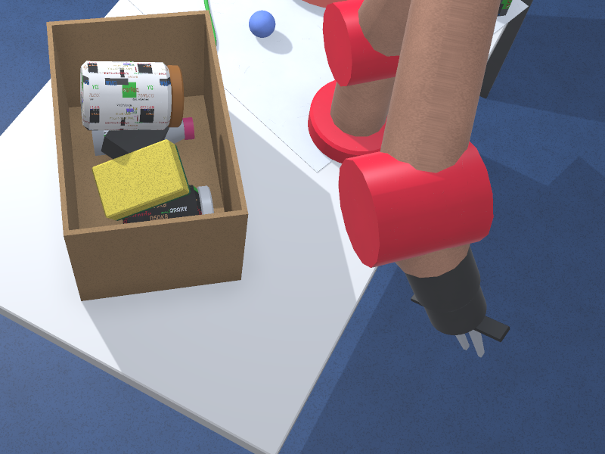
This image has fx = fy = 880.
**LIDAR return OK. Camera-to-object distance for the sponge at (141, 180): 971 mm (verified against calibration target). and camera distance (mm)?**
971 mm.

